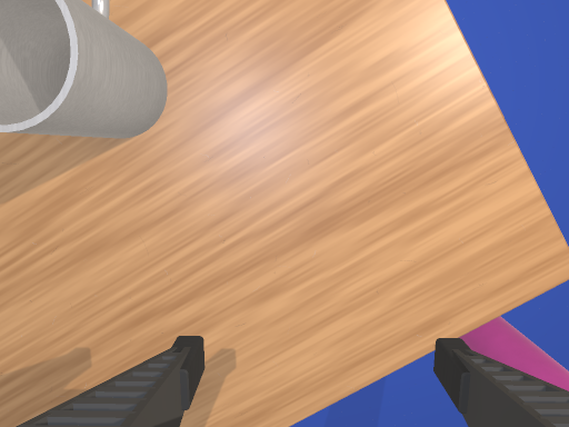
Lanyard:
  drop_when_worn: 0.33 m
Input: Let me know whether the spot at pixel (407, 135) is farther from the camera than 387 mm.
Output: nope
